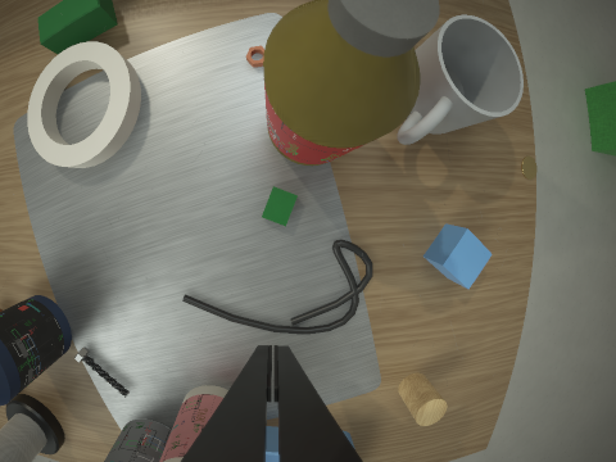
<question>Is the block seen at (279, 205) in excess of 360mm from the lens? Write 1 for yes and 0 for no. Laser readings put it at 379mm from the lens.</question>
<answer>1</answer>
